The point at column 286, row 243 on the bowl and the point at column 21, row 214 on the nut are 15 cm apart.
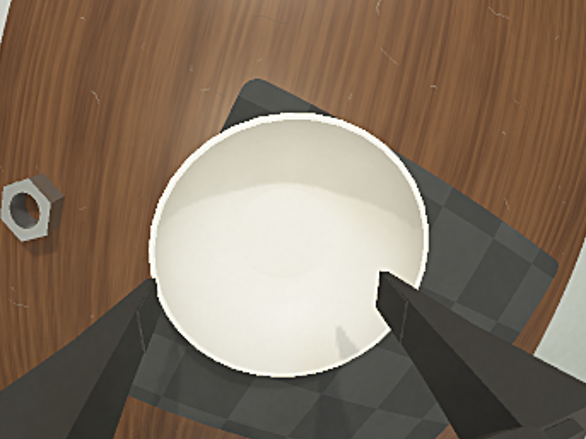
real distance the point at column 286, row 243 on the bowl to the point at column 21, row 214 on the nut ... 15 cm
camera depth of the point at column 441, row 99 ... 19 cm
